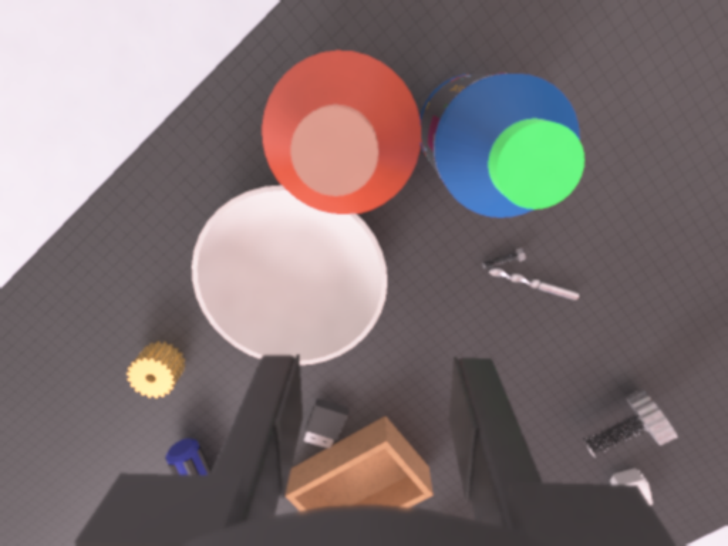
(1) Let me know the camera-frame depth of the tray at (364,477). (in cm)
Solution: 40.2cm
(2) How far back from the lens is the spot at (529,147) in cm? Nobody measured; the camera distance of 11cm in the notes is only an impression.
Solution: 16.6cm
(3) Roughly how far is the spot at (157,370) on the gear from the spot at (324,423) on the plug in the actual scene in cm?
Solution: 12.9cm
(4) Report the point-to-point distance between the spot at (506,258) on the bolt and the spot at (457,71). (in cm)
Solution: 12.2cm
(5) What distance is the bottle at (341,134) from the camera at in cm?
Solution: 16.3cm
